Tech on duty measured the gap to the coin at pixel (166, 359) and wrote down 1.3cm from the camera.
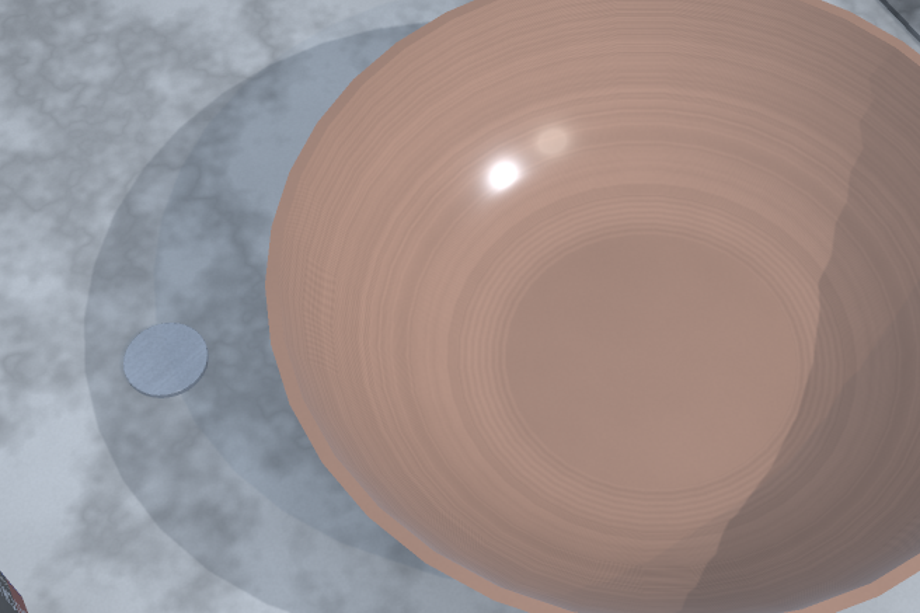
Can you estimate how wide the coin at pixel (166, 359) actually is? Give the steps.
1.3cm can't be right, so I'll go by the picture.
Distance from the camera ≈ 37.4 cm
Opposite edges: (127, 379), (204, 341)
Size in the image = √((204 − 127)² + (379 − 341)²) = 86 px
Focal length ≈ 1450 px
Actual size = distance from the camera × size in the image / focal length = 37.4 × 86 / 1450 = 2.2 cm
